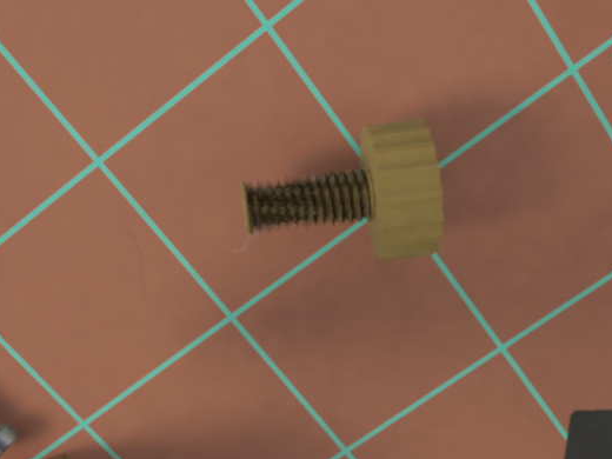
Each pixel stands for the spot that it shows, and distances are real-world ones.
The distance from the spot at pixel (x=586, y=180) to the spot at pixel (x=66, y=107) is 4 inches.
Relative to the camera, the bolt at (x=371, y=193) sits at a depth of 4 inches.
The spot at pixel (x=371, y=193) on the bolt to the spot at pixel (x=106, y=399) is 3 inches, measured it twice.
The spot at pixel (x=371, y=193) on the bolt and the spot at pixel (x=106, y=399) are 3 inches apart.
